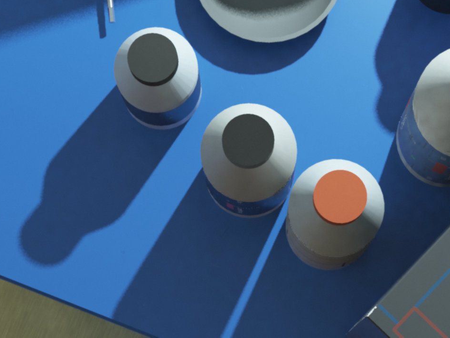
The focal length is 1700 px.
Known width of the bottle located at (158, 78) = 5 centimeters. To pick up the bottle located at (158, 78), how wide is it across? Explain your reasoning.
True size = 5.0 cm (your figure)
No estimate is needed, so the answer is 5.0 cm.
